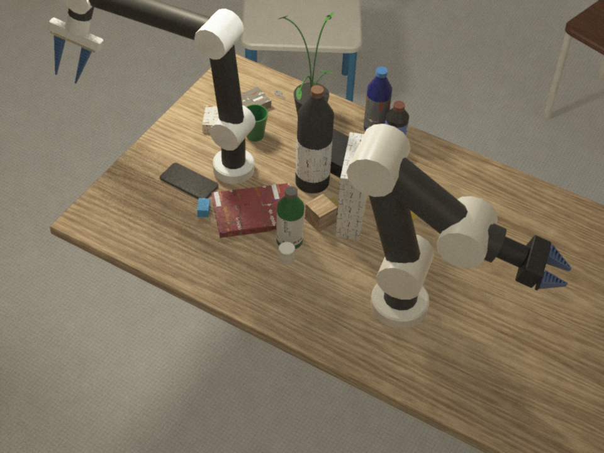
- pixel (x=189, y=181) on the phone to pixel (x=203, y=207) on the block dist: 0.12 meters
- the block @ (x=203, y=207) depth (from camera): 2.68 meters
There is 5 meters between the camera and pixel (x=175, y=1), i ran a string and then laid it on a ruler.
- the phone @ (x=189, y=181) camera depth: 2.87 meters
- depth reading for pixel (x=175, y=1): 5 meters
